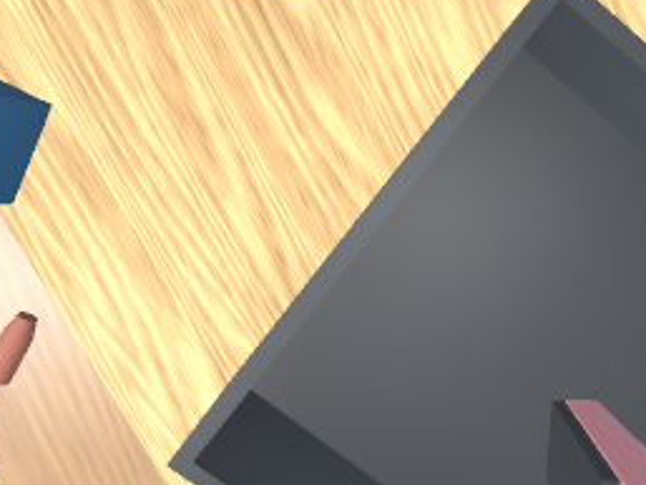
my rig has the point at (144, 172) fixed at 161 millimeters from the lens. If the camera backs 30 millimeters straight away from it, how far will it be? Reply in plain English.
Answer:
Going by the figure you gave, it's 191 millimeters.
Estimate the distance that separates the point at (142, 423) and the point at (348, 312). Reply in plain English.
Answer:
It comes to 60 millimeters.
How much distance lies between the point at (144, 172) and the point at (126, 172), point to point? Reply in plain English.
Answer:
I get 4 millimeters.
